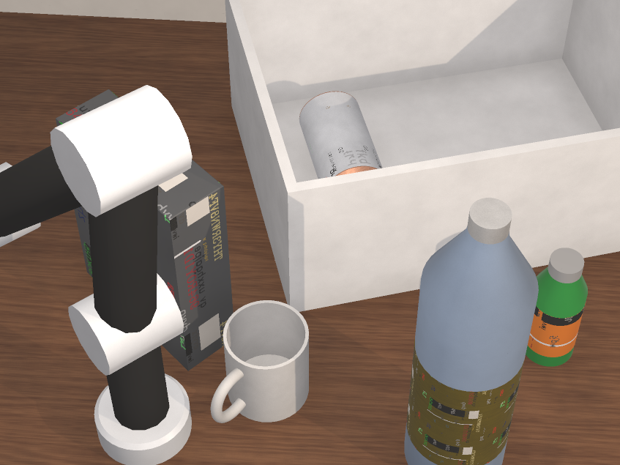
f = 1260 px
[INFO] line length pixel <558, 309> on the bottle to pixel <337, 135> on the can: 305 mm
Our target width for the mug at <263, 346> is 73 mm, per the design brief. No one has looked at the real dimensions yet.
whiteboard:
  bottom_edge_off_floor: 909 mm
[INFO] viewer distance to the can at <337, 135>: 1278 mm
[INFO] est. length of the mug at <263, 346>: 107 mm
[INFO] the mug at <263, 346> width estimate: 72 mm
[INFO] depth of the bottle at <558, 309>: 1110 mm
